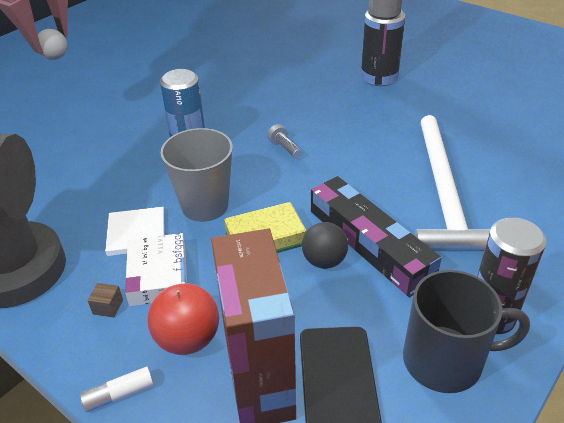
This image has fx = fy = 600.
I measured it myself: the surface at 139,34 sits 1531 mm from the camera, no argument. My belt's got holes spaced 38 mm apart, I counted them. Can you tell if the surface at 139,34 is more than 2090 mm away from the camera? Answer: No
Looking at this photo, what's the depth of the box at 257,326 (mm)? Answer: 602 mm
